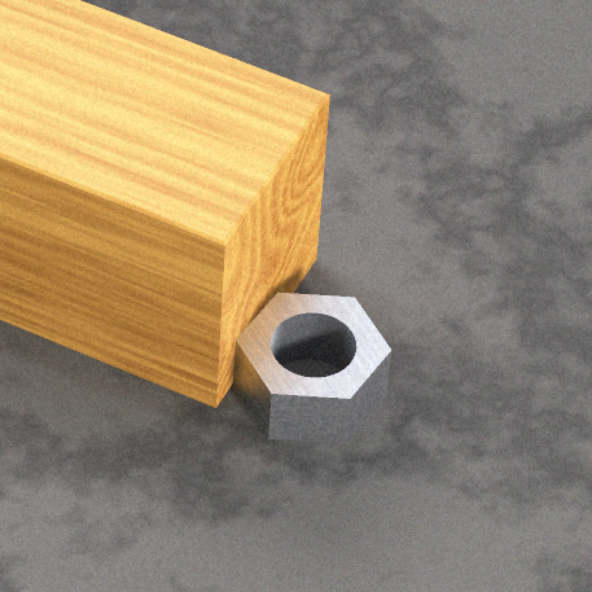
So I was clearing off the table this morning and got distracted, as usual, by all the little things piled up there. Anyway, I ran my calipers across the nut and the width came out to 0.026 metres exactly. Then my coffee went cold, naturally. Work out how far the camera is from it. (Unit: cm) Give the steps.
Physical size ~ 2.6 cm, as given
Endpoints: (235, 363), (388, 373)
Size in pixels = sqrt((388 - 235)**2 + (373 - 363)**2) = 153 px
Focal length ~ 4010 px
Distance from the camera = focal length * physical size / size in pixels = 4010 * 2.6 / 153 = 68.1 cm
